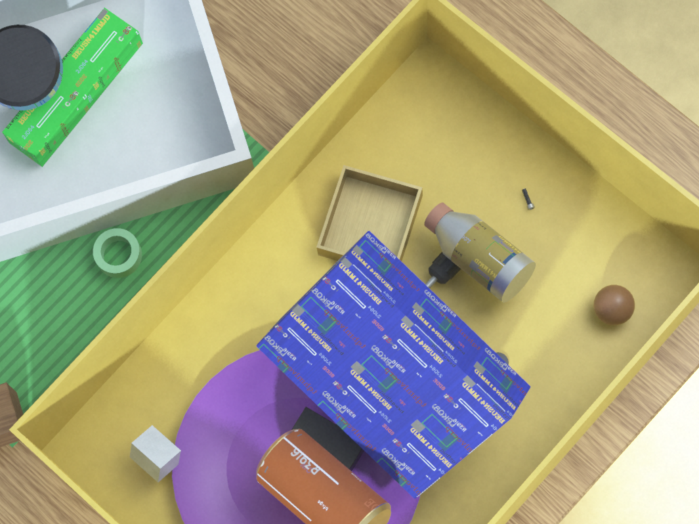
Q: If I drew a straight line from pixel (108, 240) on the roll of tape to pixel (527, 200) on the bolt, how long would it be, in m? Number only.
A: 0.43
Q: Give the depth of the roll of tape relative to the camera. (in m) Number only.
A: 1.92
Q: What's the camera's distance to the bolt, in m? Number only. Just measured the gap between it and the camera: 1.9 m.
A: 1.9
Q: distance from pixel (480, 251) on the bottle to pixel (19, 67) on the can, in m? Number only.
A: 0.51
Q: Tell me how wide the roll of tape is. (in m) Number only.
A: 0.05
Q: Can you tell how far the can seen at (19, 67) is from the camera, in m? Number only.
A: 1.9
